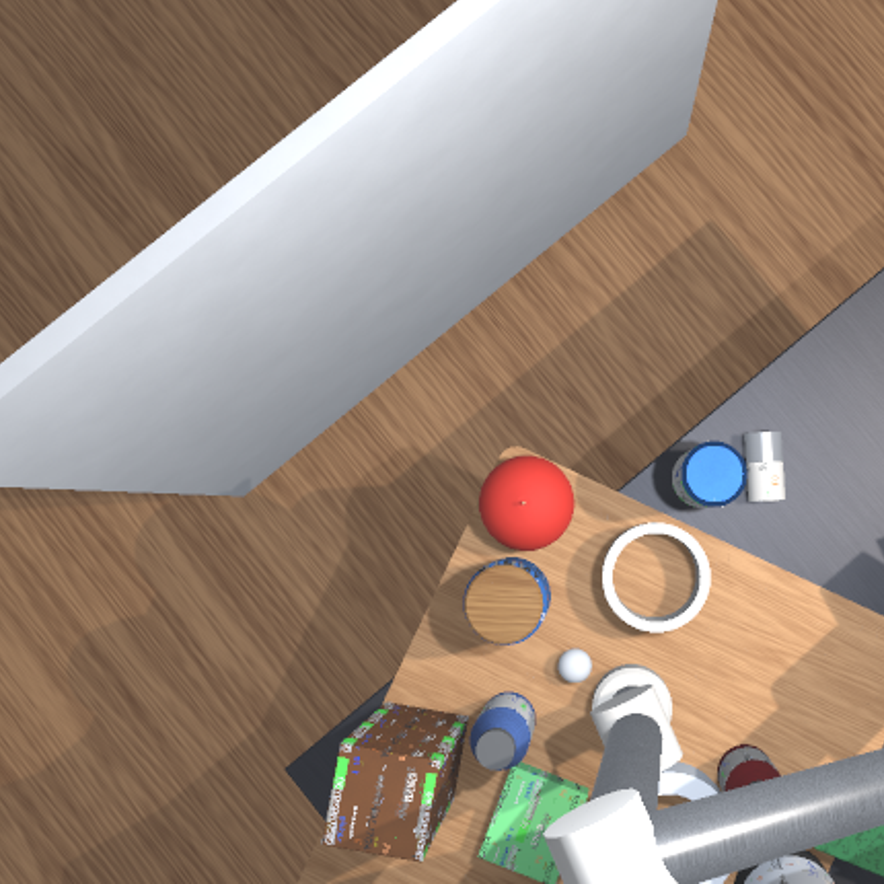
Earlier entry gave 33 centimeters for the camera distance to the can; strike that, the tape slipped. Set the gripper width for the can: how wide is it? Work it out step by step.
Distance from the camera ≈ 97.6 cm
Edges: (673, 474), (745, 474)
Size in the image = 745 − 673 = 72 px
Focal length ≈ 1220 px
Actual size = distance from the camera × size in the image ÷ focal length = 97.6 × 72 ÷ 1220 = 5.8 cm
